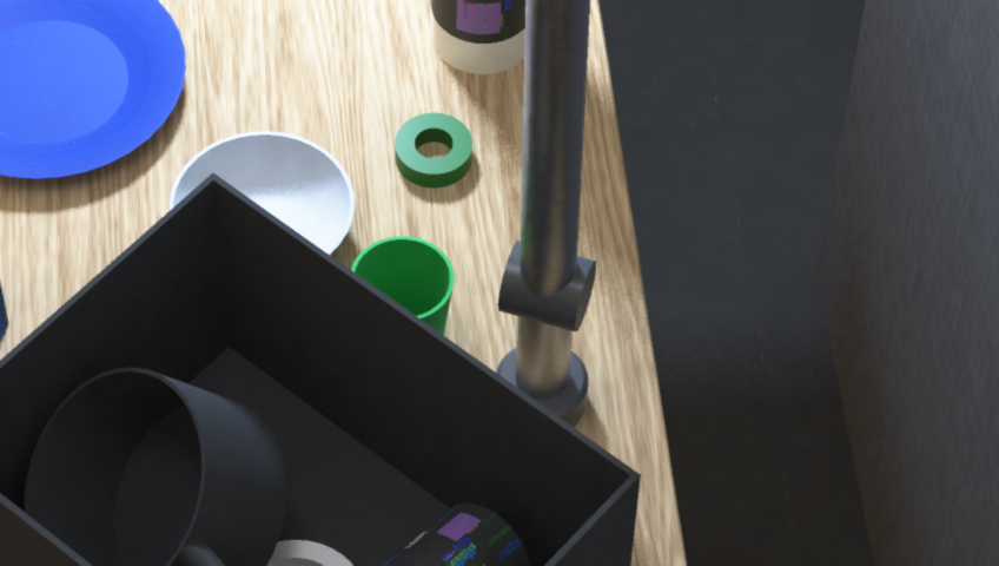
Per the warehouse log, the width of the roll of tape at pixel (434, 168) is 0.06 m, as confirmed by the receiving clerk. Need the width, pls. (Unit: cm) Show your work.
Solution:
True size = 6.0 cm (from the question)
Answer: 6.0 cm
